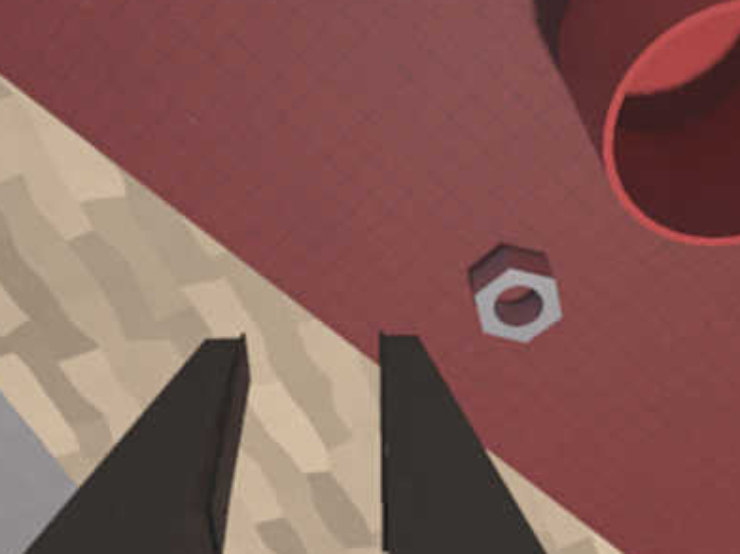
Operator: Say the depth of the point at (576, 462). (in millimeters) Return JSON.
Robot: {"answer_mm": 496}
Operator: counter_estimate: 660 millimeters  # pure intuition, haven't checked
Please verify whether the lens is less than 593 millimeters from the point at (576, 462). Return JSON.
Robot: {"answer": true}
